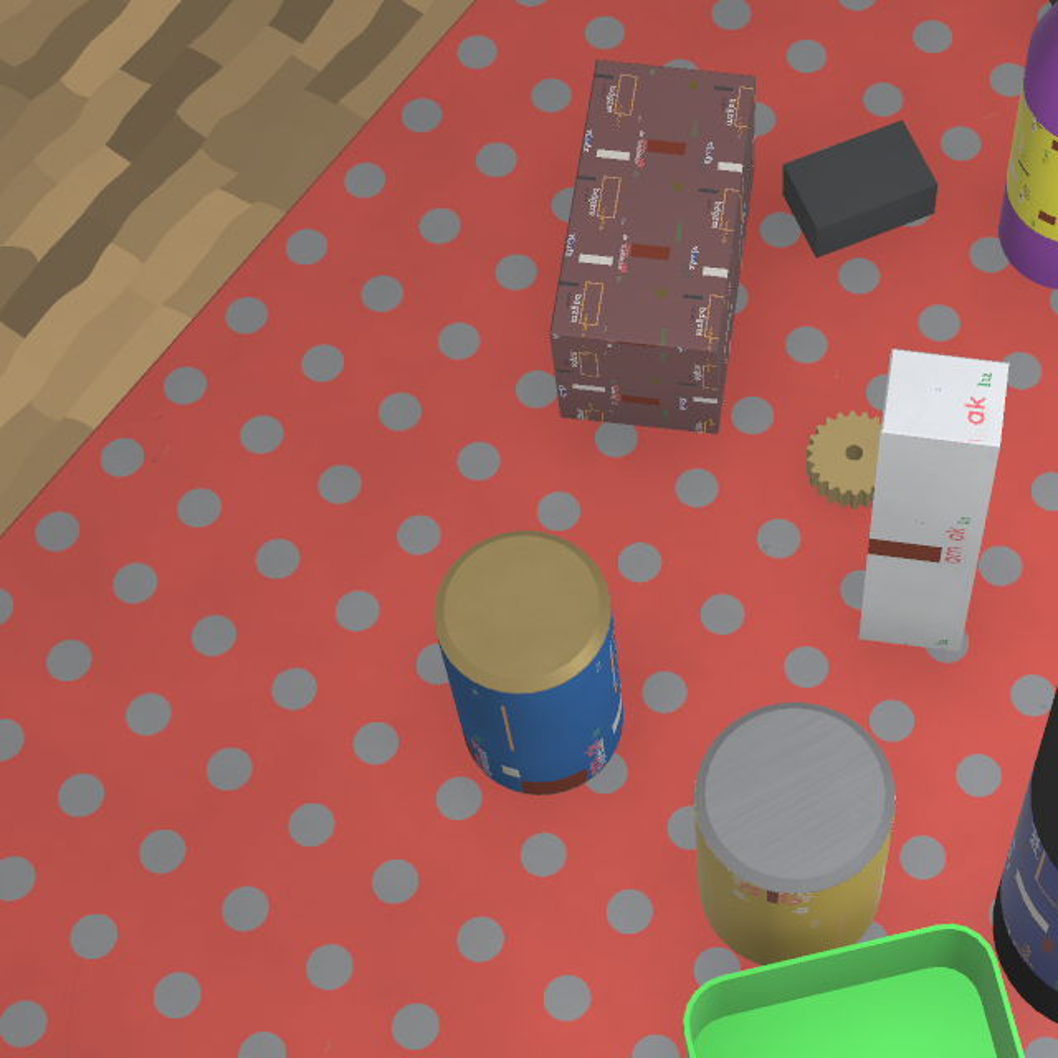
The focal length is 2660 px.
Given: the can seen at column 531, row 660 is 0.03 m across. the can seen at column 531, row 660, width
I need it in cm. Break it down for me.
True size = 3.0 cm (from the question)
There's nothing to calculate: the width is 3.0 cm.
